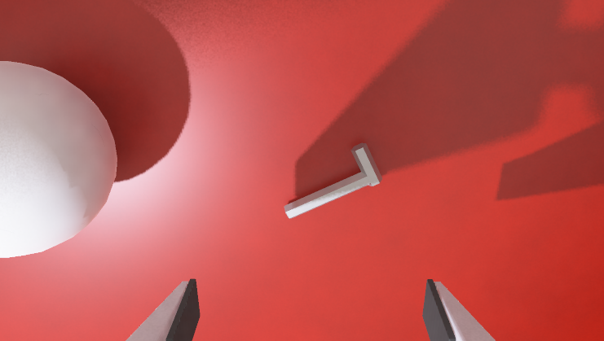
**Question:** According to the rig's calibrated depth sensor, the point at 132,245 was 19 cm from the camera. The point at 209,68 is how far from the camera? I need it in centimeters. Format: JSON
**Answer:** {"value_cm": 16.2}

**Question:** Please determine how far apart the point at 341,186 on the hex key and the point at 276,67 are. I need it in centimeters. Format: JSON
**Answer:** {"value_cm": 5}

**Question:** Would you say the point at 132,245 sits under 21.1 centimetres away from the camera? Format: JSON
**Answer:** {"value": true}

